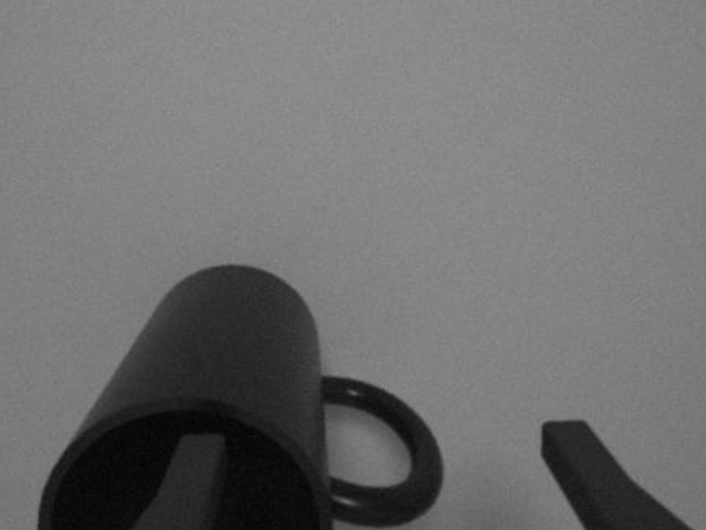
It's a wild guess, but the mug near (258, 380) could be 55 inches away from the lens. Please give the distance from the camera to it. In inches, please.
Approximately 6.4 inches
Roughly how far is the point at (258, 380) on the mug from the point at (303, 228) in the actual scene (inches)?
Approximately 3.8 inches
